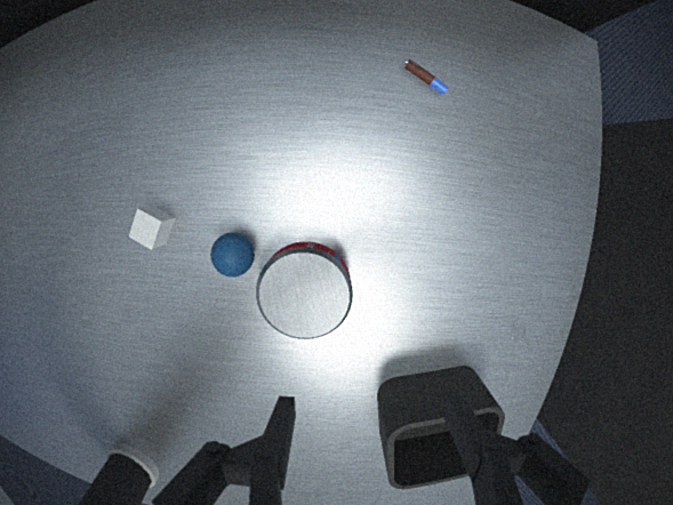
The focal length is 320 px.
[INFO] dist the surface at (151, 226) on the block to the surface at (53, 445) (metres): 0.56
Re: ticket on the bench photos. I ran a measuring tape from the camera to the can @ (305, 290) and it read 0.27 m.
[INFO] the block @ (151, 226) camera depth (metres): 0.26
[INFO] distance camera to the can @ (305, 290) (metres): 0.27
